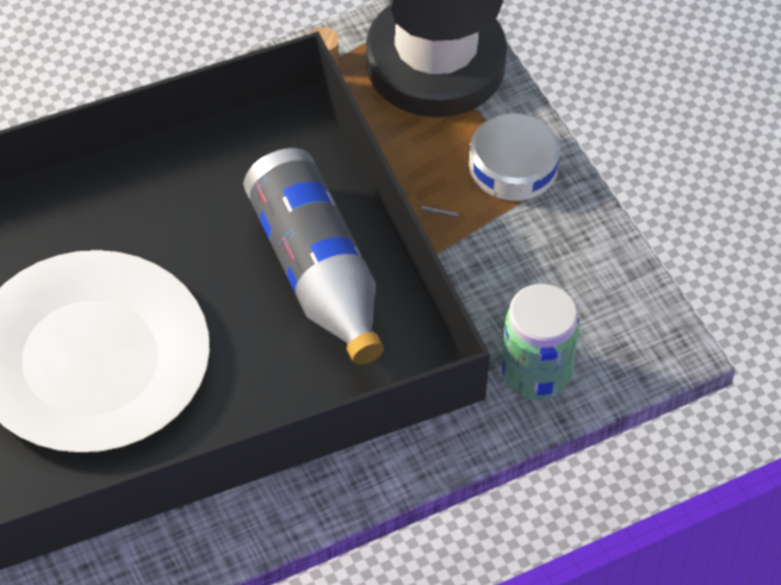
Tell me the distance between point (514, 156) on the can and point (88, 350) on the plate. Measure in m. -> 0.44
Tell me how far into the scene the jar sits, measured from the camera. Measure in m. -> 2.2
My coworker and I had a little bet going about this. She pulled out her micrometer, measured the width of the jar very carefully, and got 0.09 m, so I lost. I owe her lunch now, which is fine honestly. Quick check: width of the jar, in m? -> 0.09
